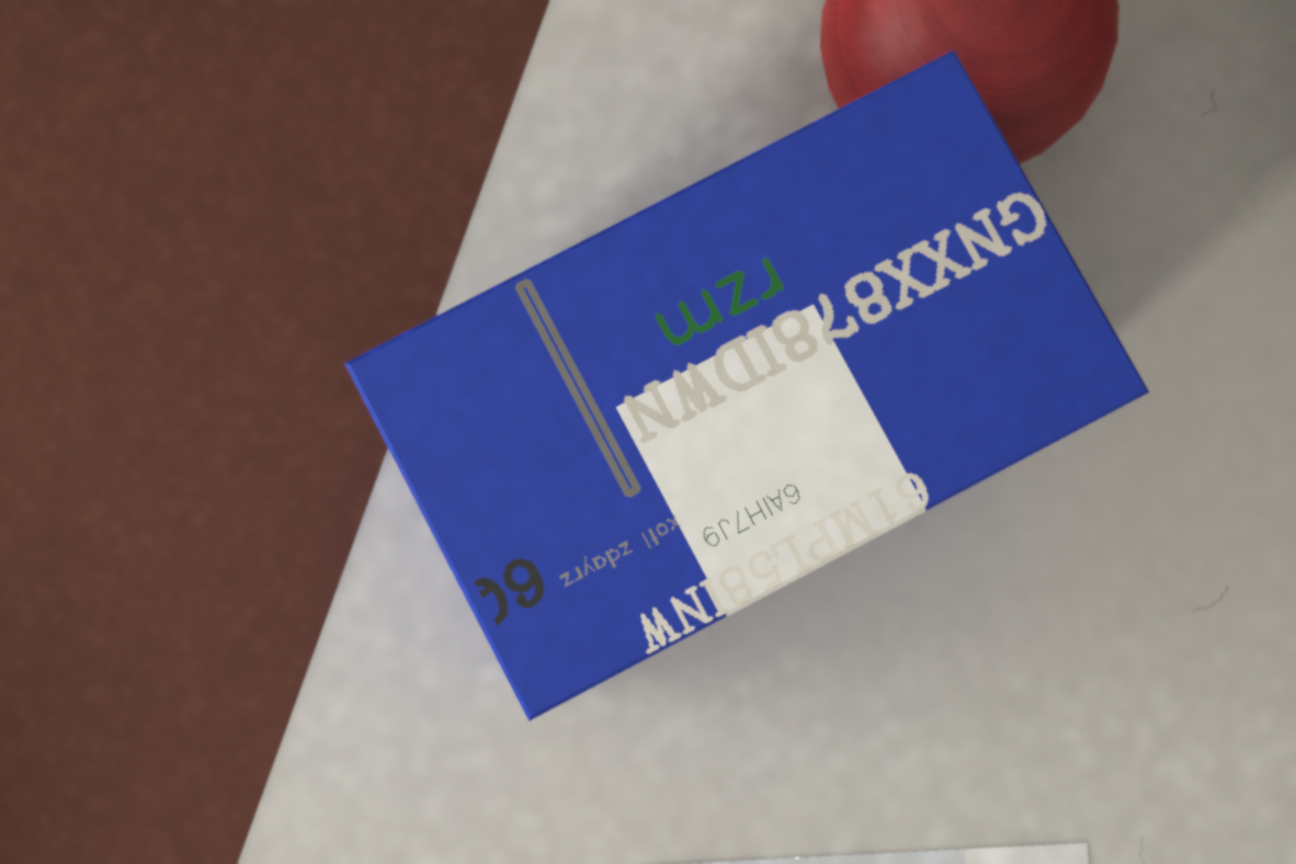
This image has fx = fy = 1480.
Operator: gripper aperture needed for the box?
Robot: ~70 millimetres.
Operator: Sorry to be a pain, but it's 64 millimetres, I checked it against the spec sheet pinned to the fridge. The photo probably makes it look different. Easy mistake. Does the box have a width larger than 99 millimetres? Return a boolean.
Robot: False
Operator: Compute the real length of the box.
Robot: ~113 millimetres.
